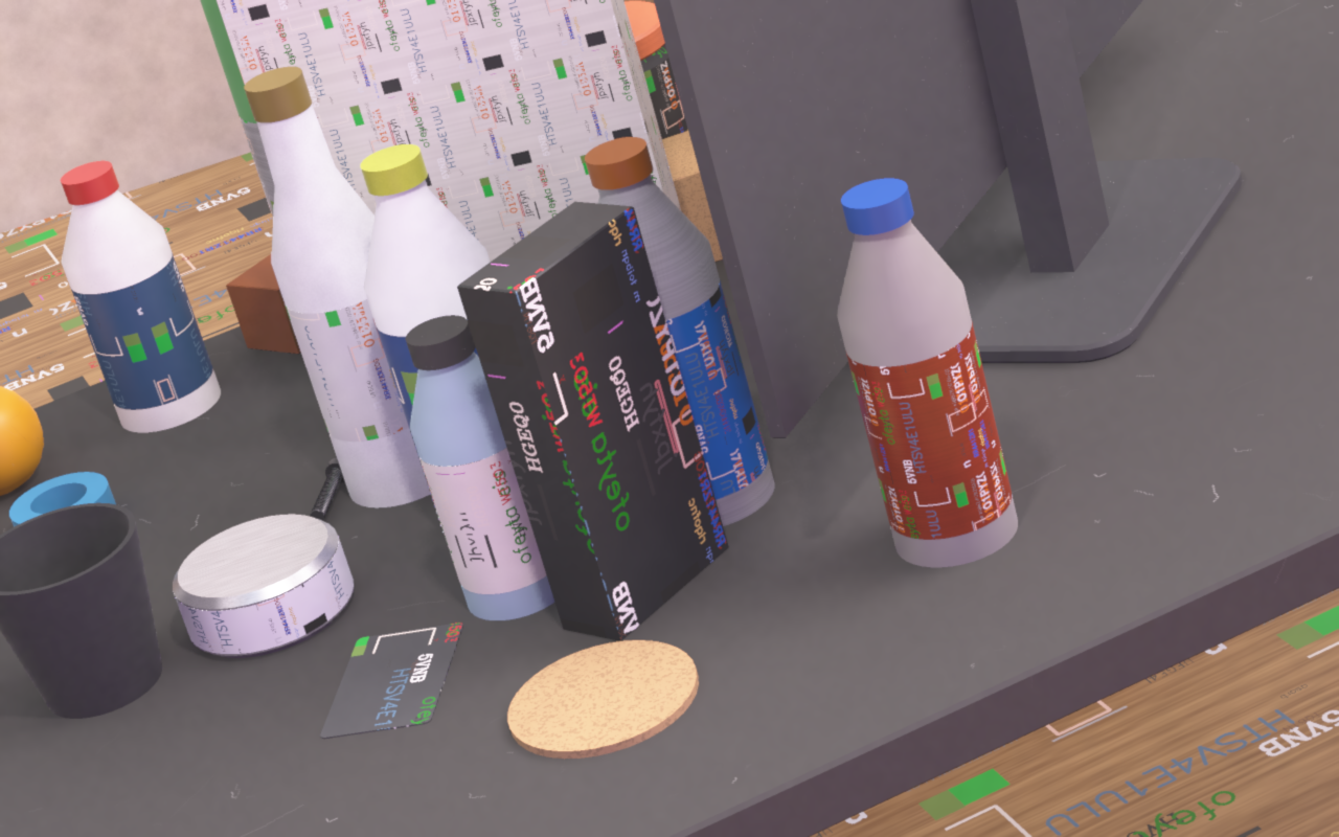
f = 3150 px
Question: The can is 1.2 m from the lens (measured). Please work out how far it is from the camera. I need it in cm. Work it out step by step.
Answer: Depth = 120.0 cm (as stated)
Answer: 120.0 cm
